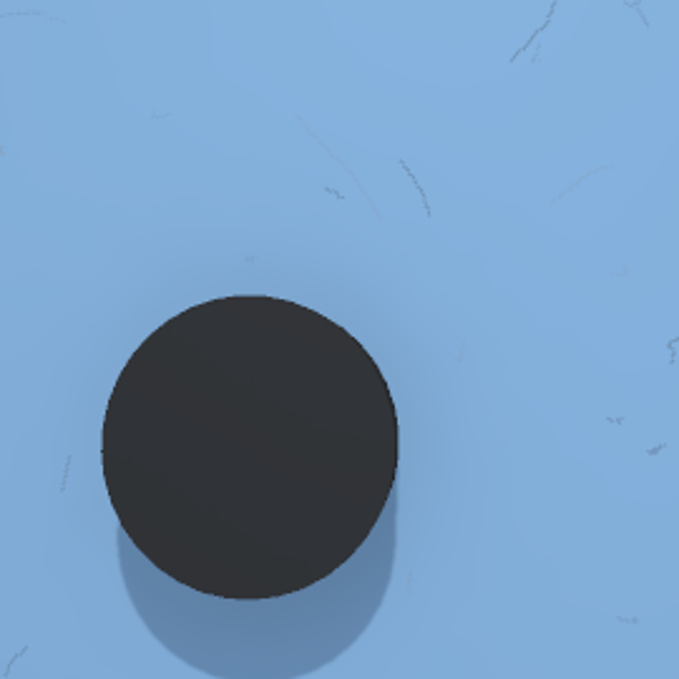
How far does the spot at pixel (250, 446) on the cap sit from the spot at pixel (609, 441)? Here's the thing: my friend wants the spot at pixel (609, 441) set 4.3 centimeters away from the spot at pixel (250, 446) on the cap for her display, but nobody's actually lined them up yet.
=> ~5.8 centimeters
